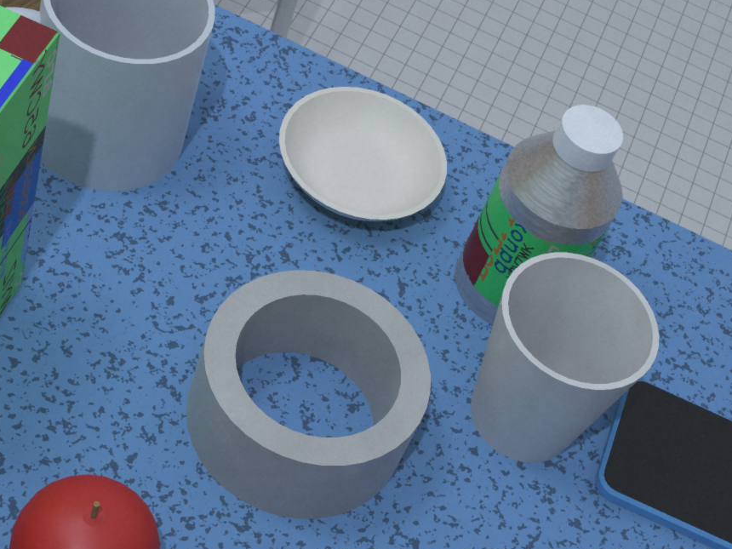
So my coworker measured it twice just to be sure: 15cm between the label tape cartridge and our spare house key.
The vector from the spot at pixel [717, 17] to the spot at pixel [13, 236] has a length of 189.7cm.
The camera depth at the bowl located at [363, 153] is 87.1cm.
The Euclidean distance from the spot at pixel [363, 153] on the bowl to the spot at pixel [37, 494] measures 29.1cm.
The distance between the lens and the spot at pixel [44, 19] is 75.7cm.
